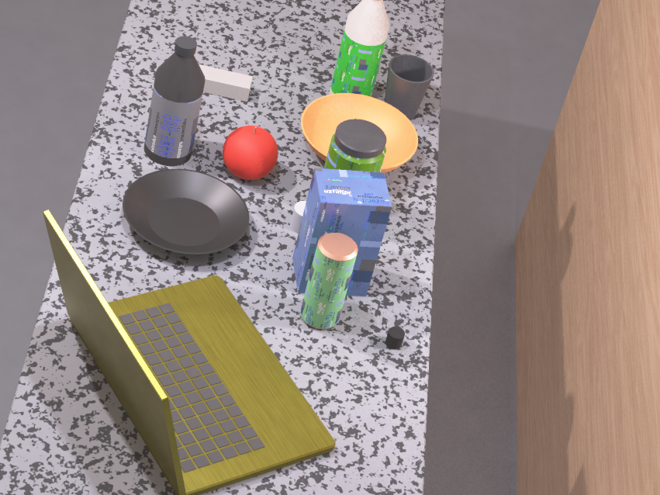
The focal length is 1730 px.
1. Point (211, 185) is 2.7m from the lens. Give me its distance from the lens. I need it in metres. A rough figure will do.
2.7m.
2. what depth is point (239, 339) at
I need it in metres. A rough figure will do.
2.5m.
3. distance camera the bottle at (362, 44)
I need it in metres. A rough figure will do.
2.9m.
